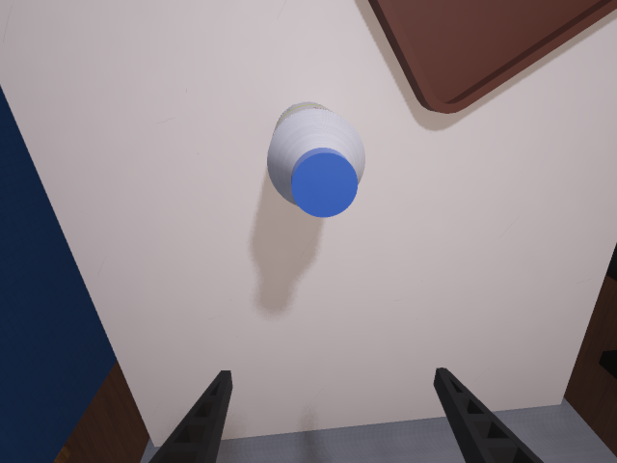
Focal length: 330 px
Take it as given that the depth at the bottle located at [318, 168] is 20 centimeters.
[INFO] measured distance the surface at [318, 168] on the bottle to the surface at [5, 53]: 40 centimeters
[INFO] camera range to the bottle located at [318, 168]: 20 centimeters
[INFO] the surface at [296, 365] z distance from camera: 56 centimeters
